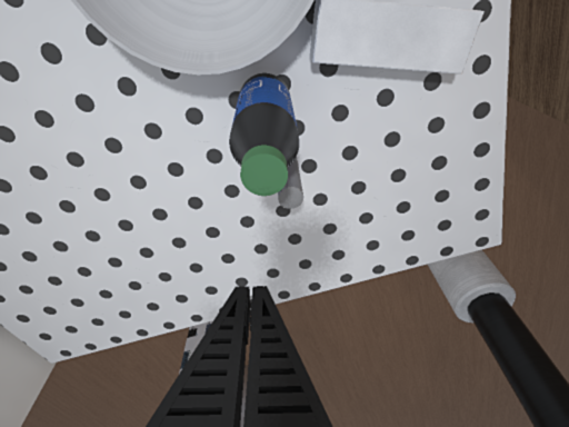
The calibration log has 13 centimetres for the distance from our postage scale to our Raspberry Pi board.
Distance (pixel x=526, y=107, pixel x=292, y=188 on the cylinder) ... 140.2 centimetres
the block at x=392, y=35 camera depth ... 29.4 centimetres
